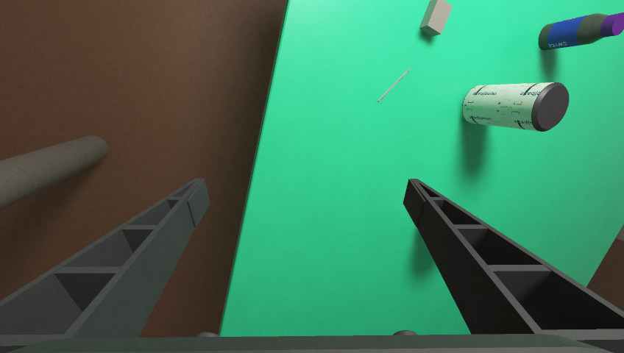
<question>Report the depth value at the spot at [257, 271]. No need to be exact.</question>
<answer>~17 inches</answer>
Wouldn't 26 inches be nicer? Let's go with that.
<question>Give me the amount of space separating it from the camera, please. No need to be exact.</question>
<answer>~17 inches</answer>
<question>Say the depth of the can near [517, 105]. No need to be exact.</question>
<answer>~14 inches</answer>
